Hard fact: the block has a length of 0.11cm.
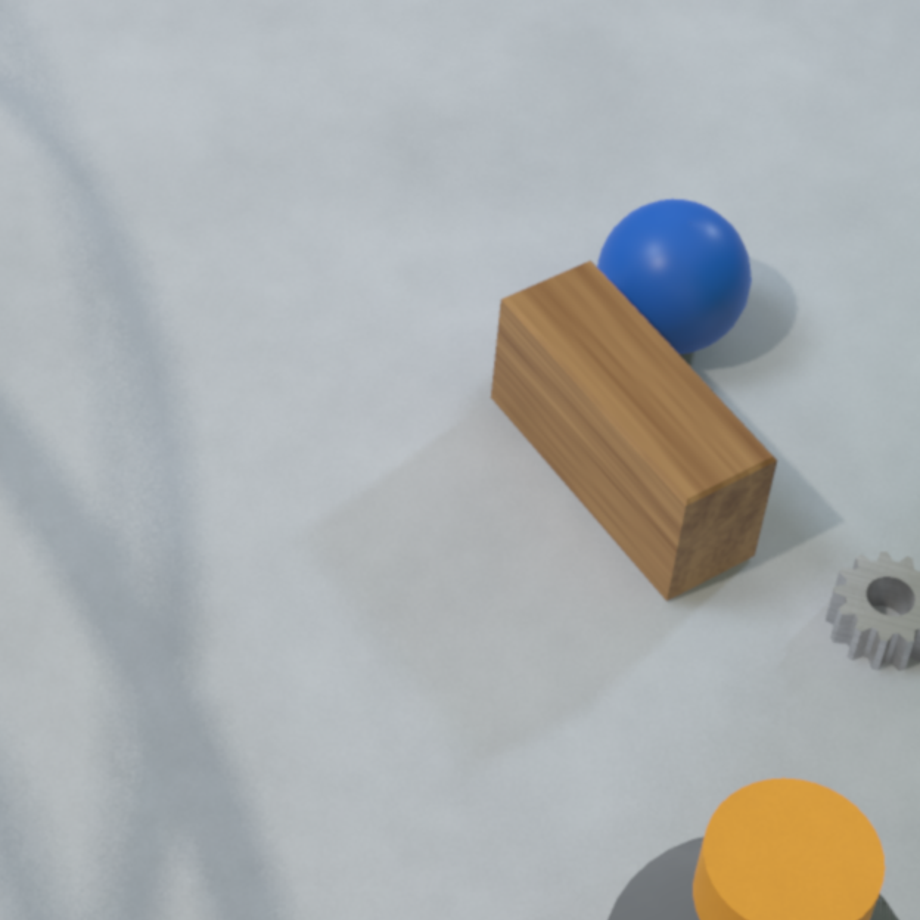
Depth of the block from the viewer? about 57.7cm
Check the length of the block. That 0.11cm doesn't fit this picture. I'd estimate 8.5cm.
